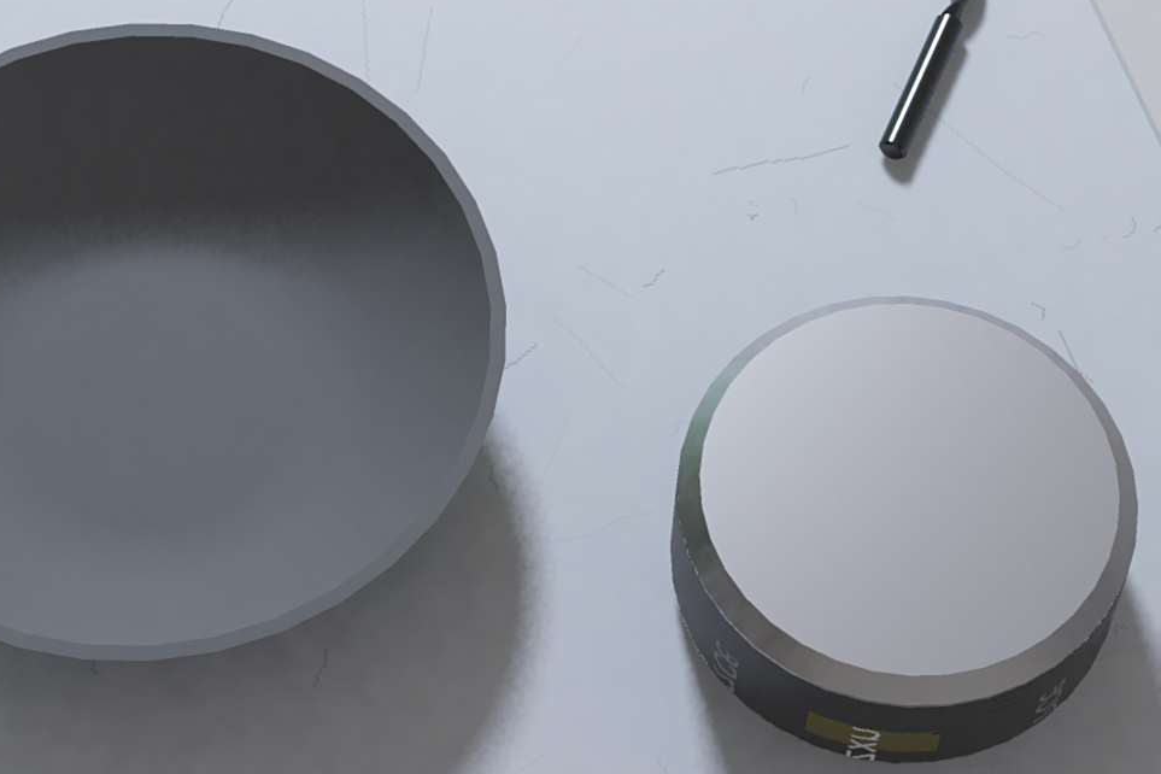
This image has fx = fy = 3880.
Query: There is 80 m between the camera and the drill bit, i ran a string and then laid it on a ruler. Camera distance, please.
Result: 80 m can't be right. It looks like about 80 cm.
